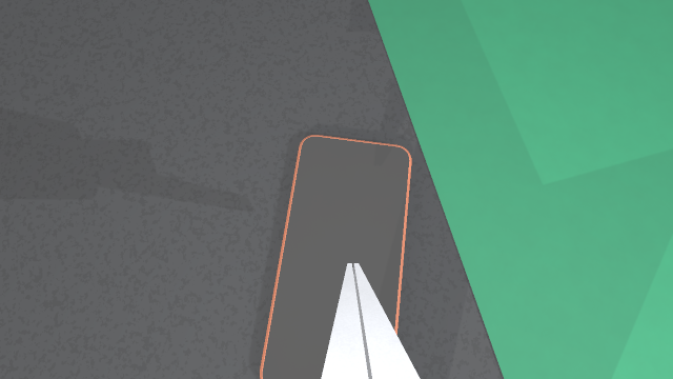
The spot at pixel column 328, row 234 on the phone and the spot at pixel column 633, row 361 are 1016 mm apart.
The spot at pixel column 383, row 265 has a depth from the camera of 192 mm.
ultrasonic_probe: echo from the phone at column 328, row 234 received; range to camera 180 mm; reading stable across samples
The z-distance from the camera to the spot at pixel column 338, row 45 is 218 mm.
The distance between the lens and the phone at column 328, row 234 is 180 mm.
